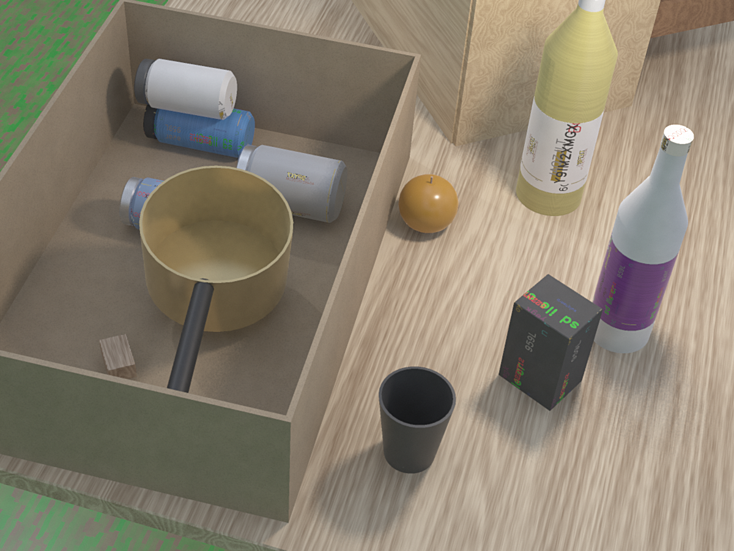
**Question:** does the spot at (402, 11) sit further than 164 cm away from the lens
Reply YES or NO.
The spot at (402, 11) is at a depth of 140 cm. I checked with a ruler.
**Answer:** NO

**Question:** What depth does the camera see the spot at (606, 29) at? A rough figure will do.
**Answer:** 115 cm

